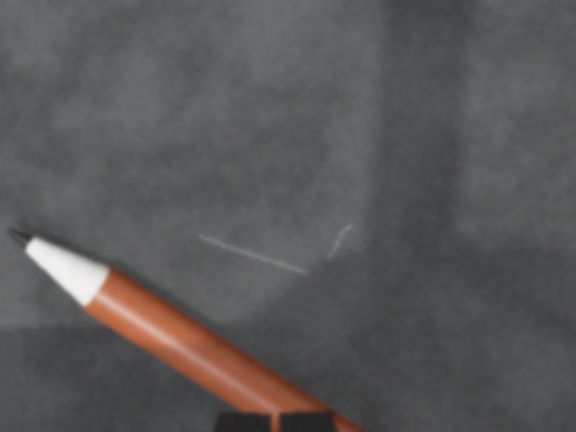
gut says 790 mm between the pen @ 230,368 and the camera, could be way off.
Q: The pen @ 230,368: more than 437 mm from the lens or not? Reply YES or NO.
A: NO
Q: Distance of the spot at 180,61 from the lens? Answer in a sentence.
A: I'd say 172 mm.
